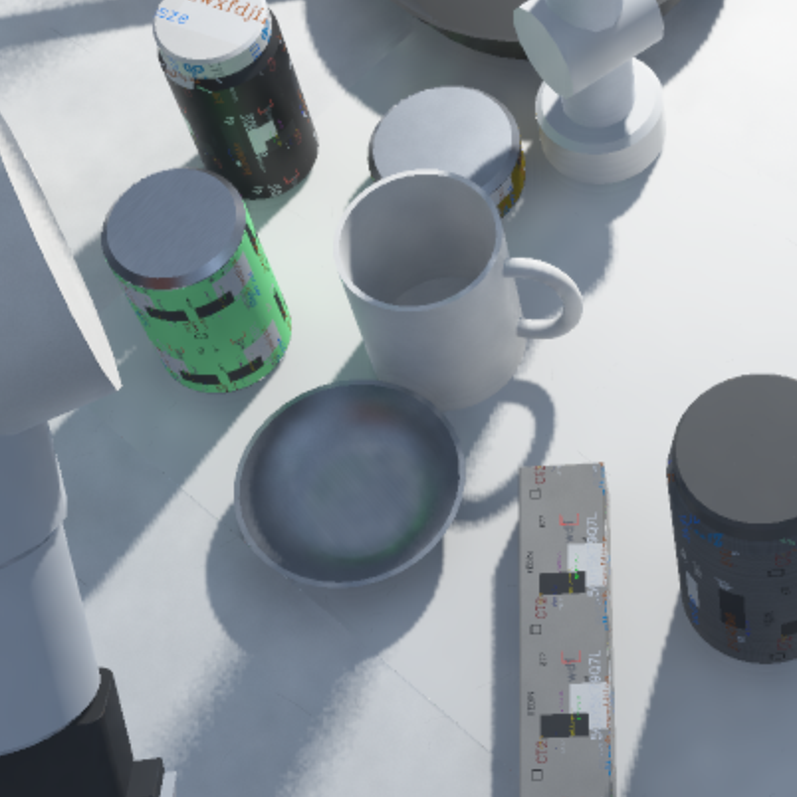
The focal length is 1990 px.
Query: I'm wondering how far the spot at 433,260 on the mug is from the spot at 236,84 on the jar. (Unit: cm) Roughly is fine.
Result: 14 centimetres
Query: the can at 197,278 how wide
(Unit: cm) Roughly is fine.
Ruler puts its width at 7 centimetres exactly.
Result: 7 centimetres
